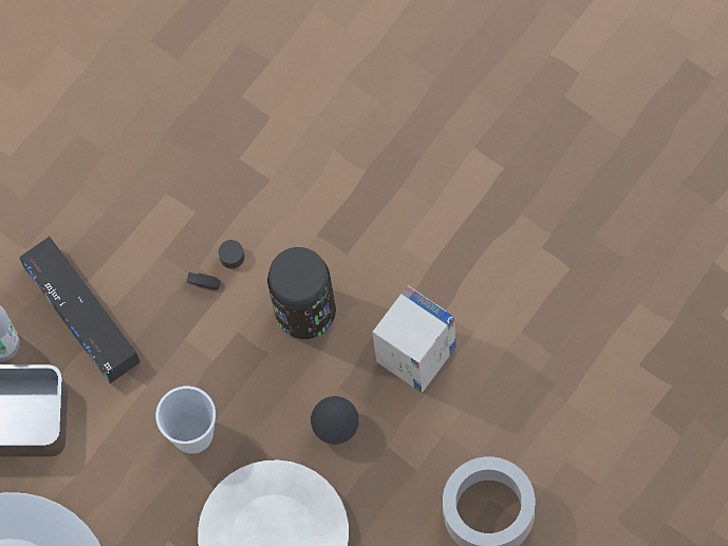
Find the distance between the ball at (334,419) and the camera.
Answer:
It's about 3.58 meters away.
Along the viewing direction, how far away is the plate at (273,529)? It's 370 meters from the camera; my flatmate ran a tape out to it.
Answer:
About 3.6 meters, going by the photo. Is 370 meters a typo?
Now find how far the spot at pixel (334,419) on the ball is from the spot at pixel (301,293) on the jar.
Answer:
It comes to 0.16 meters.
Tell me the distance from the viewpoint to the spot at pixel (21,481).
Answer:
3.64 meters, roughly.
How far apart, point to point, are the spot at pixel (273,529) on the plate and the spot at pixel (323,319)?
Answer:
About 0.25 meters apart.
